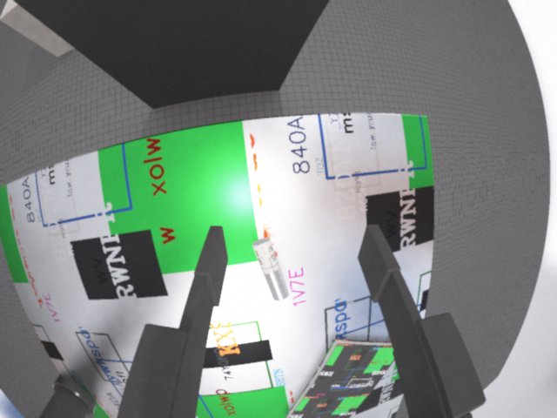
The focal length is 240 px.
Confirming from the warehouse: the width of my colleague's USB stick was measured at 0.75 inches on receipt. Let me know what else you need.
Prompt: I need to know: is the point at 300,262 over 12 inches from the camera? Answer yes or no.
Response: no

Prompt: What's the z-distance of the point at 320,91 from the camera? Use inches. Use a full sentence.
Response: The distance between the lens and the point at 320,91 is 45 inches.

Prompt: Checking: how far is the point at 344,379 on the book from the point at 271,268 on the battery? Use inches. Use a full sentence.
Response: The 3D distance between the point at 344,379 on the book and the point at 271,268 on the battery comes to 9 inches.

